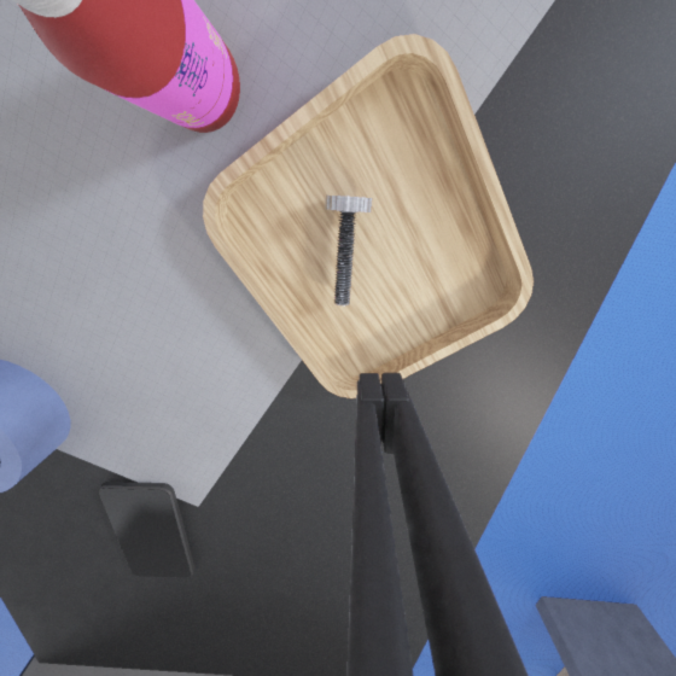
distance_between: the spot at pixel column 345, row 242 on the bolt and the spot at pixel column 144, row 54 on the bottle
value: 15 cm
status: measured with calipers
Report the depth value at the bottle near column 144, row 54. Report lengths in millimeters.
About 134 mm.
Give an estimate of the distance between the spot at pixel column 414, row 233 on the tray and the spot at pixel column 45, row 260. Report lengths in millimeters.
About 335 mm.
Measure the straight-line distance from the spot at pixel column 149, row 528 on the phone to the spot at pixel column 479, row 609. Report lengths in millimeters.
About 510 mm.
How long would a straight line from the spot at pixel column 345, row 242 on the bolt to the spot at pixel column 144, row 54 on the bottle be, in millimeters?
150 mm.
